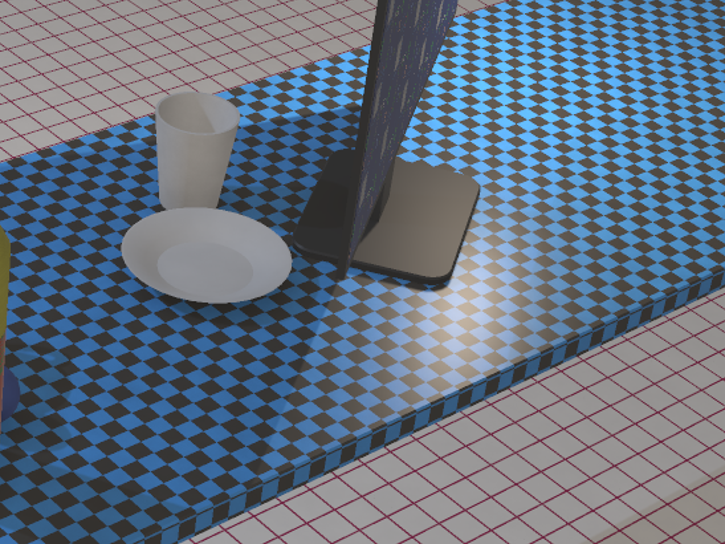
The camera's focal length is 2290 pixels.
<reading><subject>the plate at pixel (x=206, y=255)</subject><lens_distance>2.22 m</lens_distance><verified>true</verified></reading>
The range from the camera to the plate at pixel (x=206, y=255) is 2.22 m.
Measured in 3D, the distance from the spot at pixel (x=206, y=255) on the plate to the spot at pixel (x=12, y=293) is 0.2 m.
